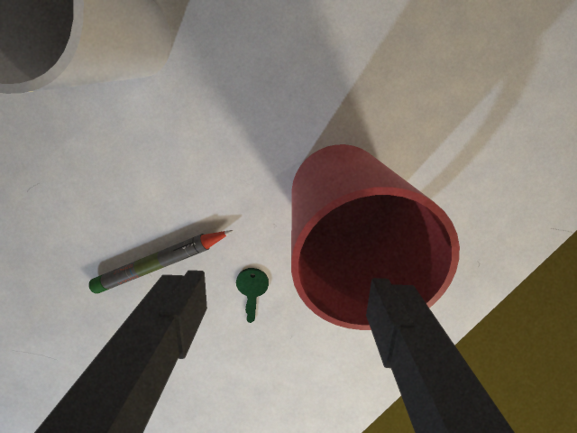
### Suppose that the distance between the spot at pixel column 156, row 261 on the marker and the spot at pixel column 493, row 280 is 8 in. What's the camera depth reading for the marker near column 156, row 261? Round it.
6 in

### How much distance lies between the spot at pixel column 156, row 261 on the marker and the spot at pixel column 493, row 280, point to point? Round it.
8 in

